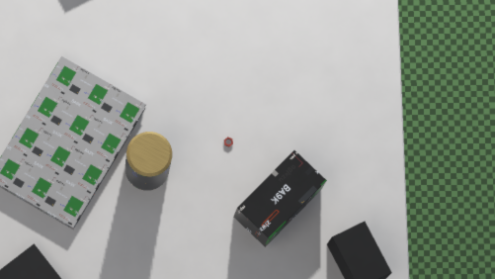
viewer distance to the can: 3.2 m
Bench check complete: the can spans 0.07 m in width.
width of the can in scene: 0.07 m
